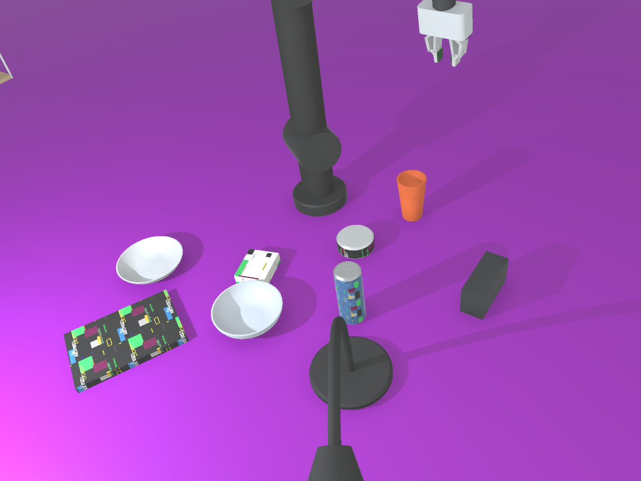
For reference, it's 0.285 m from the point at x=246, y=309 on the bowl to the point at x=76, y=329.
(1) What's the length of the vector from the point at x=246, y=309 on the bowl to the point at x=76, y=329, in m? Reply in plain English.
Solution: It comes to 0.285 m.
